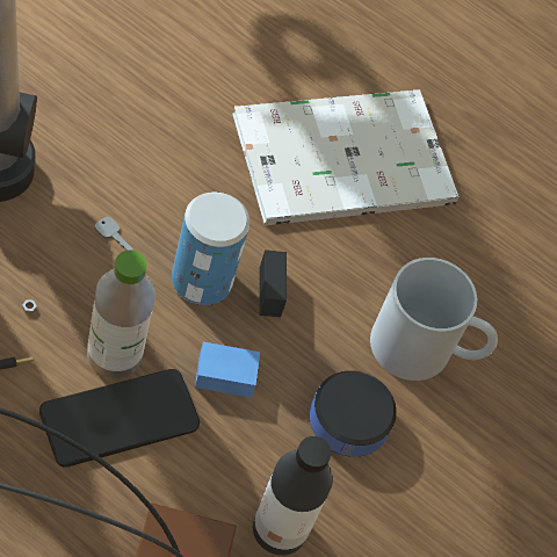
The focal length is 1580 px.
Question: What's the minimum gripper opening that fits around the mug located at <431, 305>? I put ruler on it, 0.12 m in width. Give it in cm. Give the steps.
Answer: Real span ≈ 12.0 cm (given)
No estimate is needed, so the answer is 12.0 cm.
